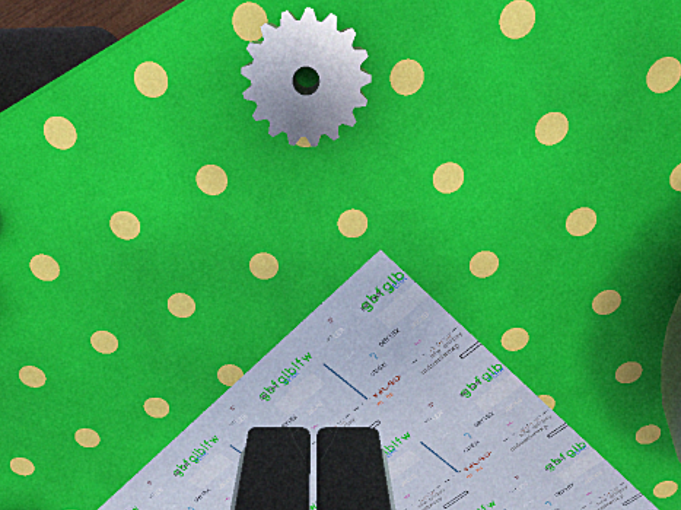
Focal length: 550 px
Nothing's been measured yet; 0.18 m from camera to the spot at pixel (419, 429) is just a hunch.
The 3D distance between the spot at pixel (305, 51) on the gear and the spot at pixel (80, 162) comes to 0.093 m.
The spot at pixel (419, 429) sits 0.247 m from the camera.
